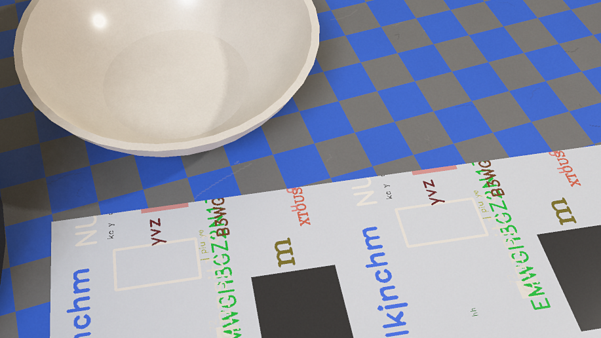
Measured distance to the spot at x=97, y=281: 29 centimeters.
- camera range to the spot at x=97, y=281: 29 centimeters
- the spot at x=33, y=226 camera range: 30.5 centimeters
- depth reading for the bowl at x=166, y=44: 37.4 centimeters
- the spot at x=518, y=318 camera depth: 29.3 centimeters
